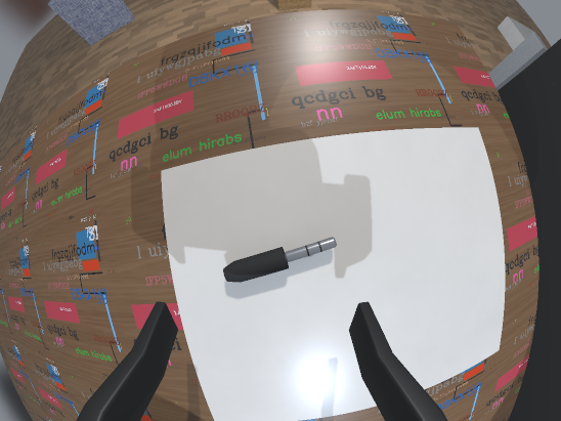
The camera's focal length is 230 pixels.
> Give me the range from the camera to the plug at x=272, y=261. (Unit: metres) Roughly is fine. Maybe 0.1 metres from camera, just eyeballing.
The distance between the lens and the plug at x=272, y=261 is 0.12 metres.
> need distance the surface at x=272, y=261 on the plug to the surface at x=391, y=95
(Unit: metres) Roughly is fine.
The surface at x=272, y=261 on the plug and the surface at x=391, y=95 are 0.14 metres apart.
